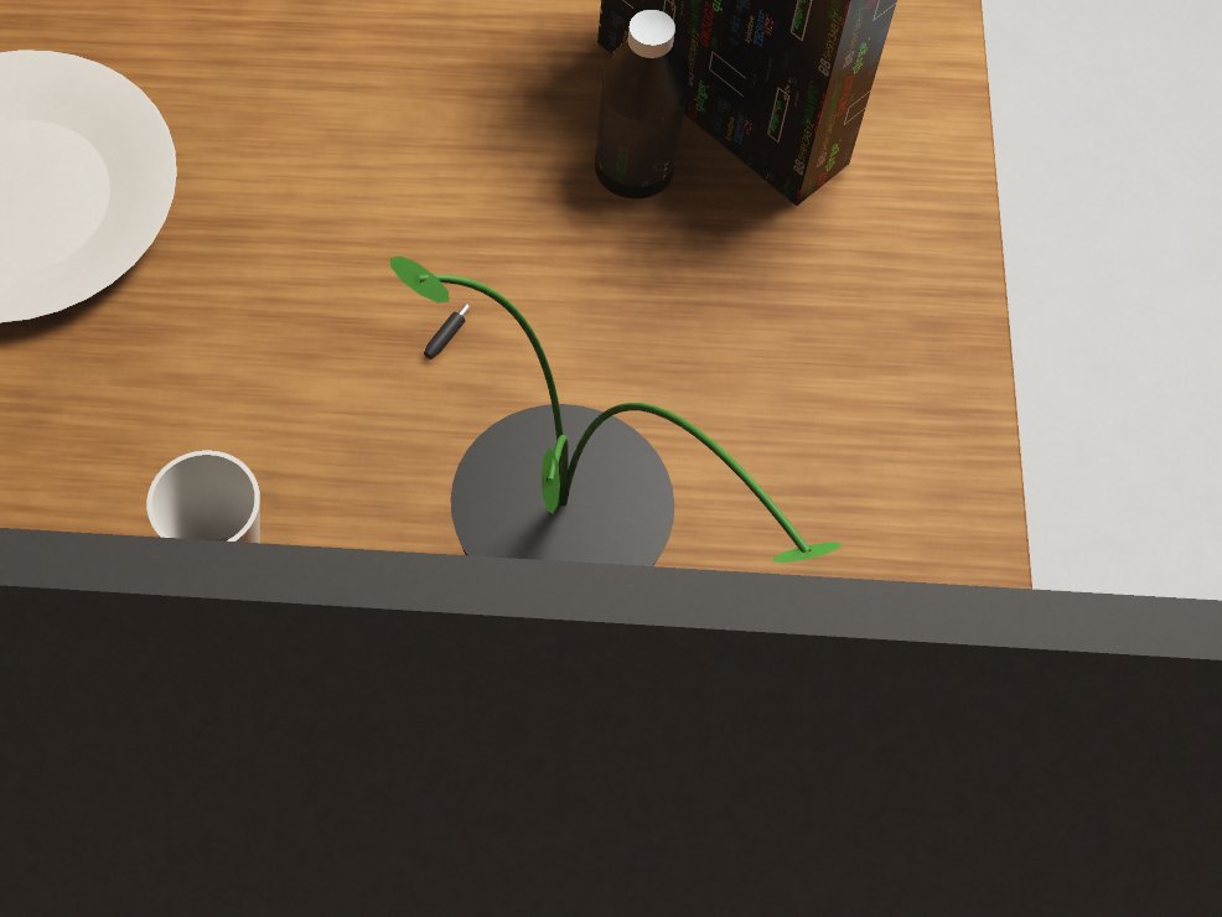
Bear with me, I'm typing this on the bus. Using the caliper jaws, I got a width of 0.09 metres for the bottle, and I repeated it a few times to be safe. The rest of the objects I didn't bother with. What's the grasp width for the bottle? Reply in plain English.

The physical width of the bottle comes out to 0.09 metres.

